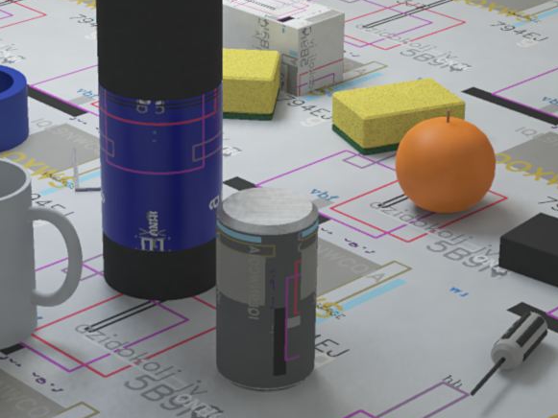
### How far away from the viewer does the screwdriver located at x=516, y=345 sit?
1254 mm

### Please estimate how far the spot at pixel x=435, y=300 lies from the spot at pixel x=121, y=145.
254 mm

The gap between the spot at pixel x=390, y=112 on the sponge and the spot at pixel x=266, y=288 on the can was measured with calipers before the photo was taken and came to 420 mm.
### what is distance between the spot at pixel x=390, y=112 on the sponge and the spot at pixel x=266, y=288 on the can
420 mm

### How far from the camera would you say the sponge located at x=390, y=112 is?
1576 mm

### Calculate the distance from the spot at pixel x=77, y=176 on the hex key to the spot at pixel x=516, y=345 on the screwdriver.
442 mm

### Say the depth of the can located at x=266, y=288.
1191 mm

